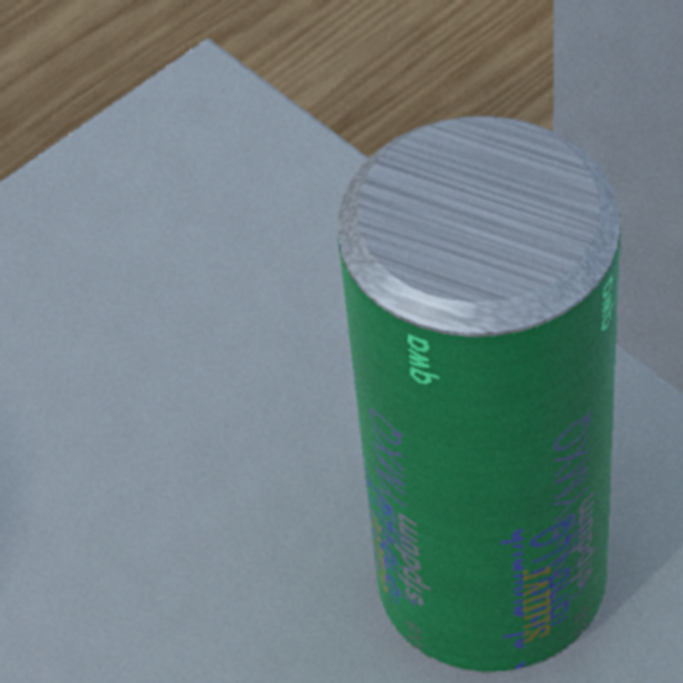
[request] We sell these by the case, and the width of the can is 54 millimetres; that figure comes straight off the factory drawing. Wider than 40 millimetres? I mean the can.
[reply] yes
